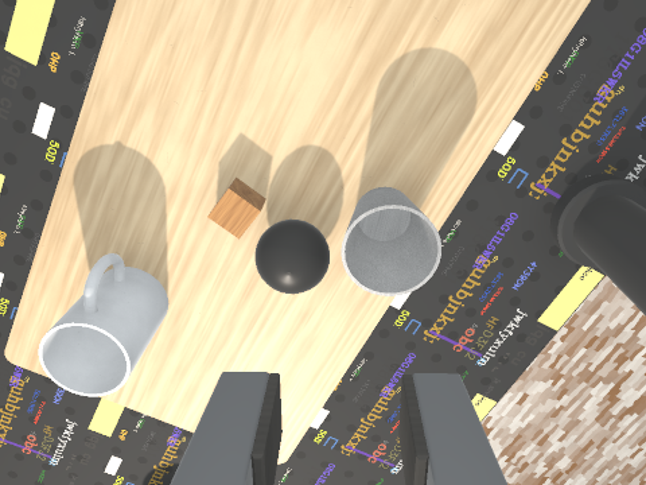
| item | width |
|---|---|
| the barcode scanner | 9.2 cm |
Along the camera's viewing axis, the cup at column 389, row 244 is 48.9 cm out.
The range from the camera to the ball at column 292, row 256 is 43.7 cm.
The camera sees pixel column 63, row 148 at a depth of 47.7 cm.
